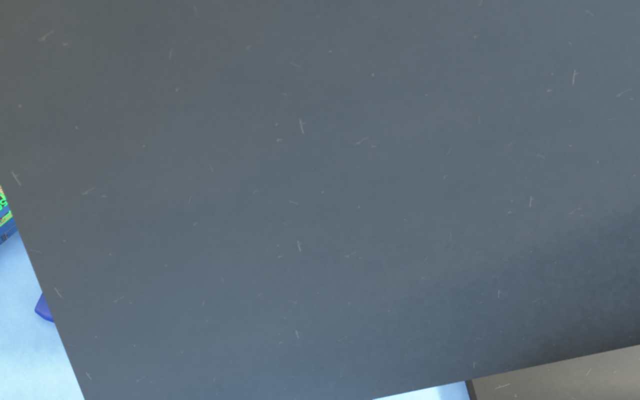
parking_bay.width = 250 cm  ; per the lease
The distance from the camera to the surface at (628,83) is 38.9 cm.
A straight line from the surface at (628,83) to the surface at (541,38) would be 4.4 cm long.
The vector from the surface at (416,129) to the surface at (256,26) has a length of 7.7 cm.
